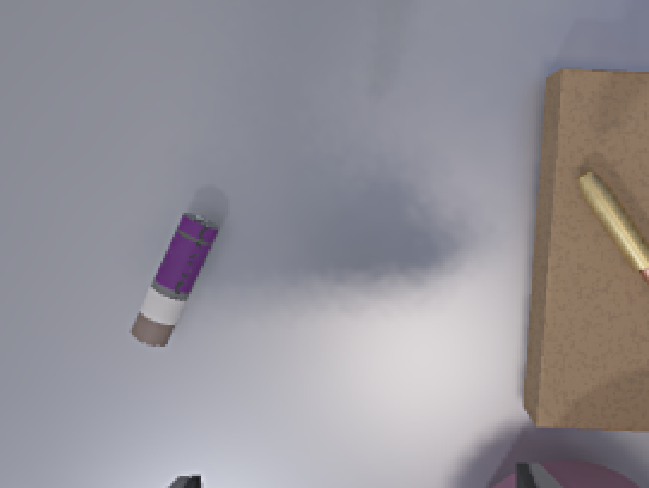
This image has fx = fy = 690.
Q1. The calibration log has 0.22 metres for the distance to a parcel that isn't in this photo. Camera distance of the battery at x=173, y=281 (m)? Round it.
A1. I'd estimate 0.26 metres.

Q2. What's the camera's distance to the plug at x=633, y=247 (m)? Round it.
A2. Somewhere near 0.23 metres.

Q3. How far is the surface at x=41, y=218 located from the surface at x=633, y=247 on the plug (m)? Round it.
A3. Roughly 0.22 metres in a straight line.

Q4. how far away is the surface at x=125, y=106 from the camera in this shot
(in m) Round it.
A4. About 0.27 metres.

